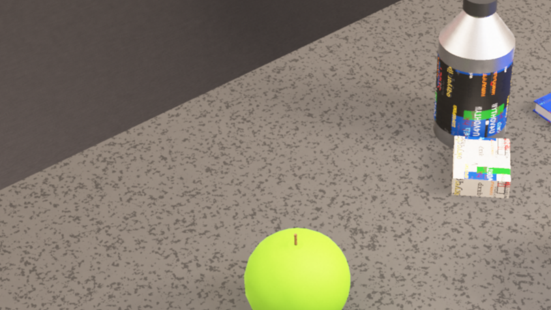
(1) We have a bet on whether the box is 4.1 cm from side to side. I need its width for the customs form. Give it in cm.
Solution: The box: about 4.9 cm.
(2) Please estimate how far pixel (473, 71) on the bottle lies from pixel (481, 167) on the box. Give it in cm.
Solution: I'd say 8.5 cm.
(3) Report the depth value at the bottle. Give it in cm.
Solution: 96.4 cm.
